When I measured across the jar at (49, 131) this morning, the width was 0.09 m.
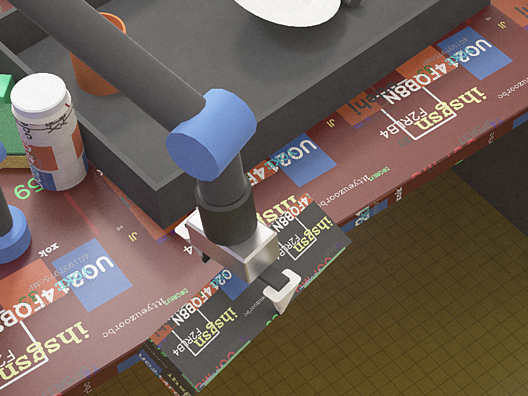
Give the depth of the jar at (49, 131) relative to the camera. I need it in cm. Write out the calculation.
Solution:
Physical span ≈ 9.0 cm (as stated)
Edges: (21, 139), (77, 124)
Span in pixels = sqrt((77 - 21)^2 + (139 - 124)^2) = 58 px
Focal length ≈ 1140 px
Depth = focal length * physical span / span in pixels = 1140 * 9.0 / 58 = 176.9 cm
